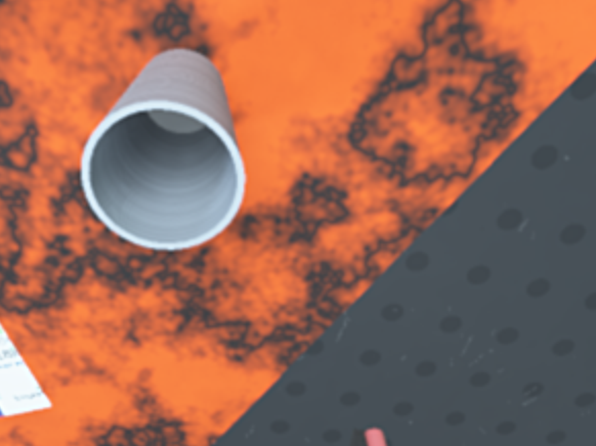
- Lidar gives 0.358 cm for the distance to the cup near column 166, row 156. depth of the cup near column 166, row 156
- It looks closer to 0.358 m, so I'd double-check that 0.358 cm.
